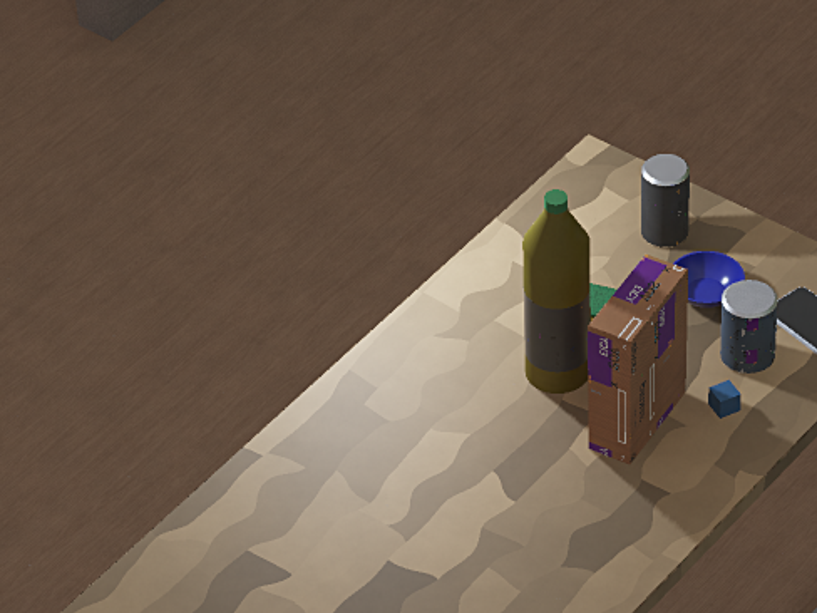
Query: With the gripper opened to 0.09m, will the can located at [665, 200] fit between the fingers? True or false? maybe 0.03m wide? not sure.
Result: True
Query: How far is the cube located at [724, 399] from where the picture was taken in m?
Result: 5m
